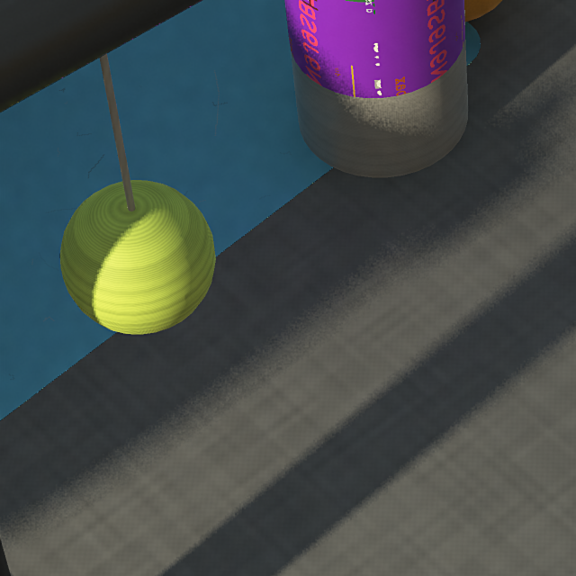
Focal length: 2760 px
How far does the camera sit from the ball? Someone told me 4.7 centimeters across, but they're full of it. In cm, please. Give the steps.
Physical size ≈ 3.9 cm
Opposite edges: (61, 268), (214, 246)
Apparent size = √((214 - 61)² + (268 - 246)²) = 155 px
Depth = focal length × physical size / apparent size = 2760 × 3.9 / 155 = 69.4 cm
